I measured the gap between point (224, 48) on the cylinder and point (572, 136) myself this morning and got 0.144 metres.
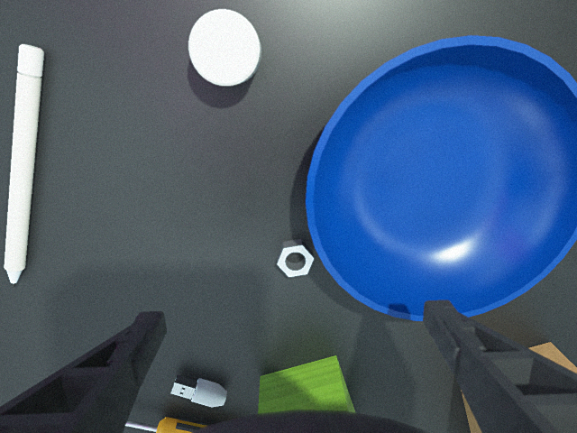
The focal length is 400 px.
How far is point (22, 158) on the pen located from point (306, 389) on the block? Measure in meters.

0.176 metres

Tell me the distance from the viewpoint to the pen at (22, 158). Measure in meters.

0.175 metres

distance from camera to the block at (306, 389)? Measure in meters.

0.209 metres

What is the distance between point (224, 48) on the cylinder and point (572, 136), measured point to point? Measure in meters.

0.144 metres

